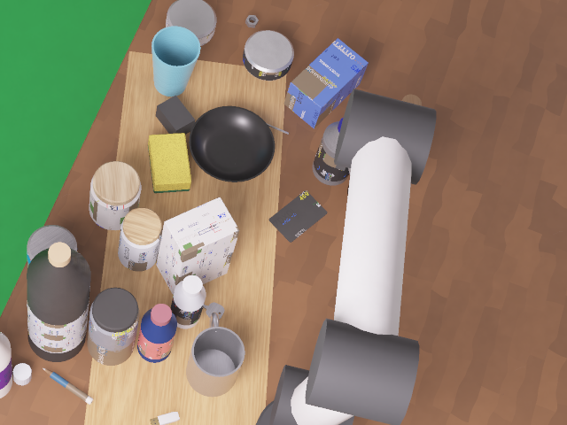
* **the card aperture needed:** 5 cm
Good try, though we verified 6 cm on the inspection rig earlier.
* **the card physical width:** 6 cm
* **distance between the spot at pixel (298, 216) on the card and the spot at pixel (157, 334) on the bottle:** 42 cm
